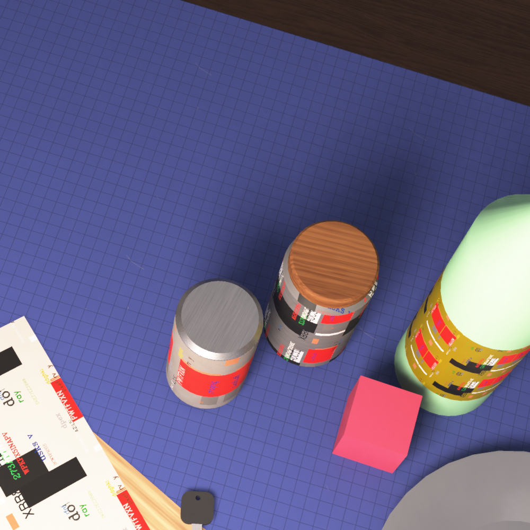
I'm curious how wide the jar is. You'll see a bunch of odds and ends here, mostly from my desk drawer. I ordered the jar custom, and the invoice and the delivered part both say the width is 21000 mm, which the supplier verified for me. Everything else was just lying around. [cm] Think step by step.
21000 mm can't be right, so I'll go by the picture.
Distance from the camera ~ 99.0 cm
Opposite edges: (279, 272), (362, 314)
Span in pixels = sqrt((362 - 279)**2 + (314 - 272)**2) = 93 px
Focal length ~ 1290 px
Actual span = distance from the camera * span in pixels / focal length = 99.0 * 93 / 1290 = 7.1 cm
